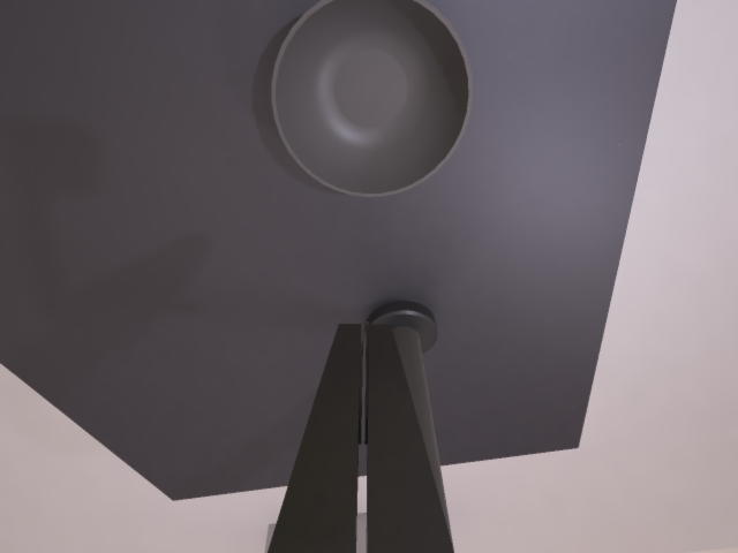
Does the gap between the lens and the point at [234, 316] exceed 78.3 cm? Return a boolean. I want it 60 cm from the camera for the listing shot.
false
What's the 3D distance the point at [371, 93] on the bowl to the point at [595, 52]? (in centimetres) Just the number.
18.1
